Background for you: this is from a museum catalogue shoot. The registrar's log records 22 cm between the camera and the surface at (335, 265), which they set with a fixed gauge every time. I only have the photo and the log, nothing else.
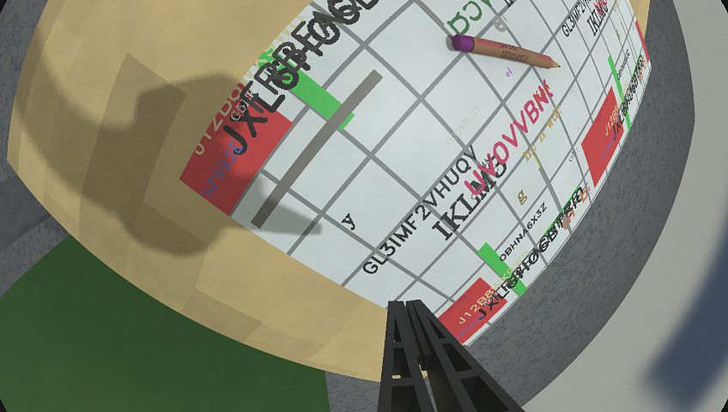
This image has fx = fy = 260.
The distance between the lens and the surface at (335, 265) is 22 cm.
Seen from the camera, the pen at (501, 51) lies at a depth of 16 cm.
